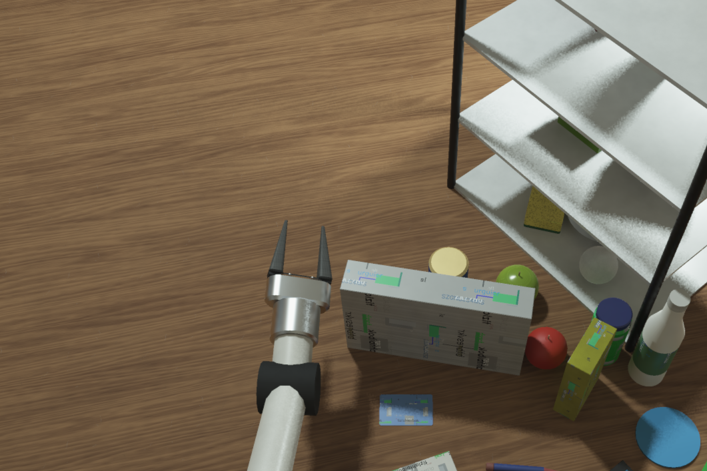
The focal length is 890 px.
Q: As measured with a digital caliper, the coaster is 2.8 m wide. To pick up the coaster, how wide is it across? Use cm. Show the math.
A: 2.8 m can't be right, so I'll go by the picture.
Depth ≈ 140.5 cm
Endpoints: (644, 413), (691, 460)
Size in the image = √((691 − 644)² + (460 − 413)²) = 66 px
Physical size = depth × size in the image ÷ focal length = 140.5 × 66 ÷ 890 = 10.4 cm
